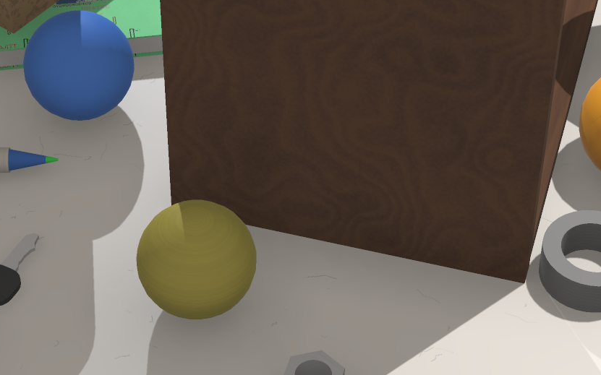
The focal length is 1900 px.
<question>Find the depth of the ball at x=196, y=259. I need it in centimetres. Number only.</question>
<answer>86.2</answer>
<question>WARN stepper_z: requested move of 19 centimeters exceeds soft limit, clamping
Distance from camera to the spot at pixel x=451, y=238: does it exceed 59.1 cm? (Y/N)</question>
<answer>Y</answer>
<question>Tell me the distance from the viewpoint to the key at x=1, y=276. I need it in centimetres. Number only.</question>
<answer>91.5</answer>
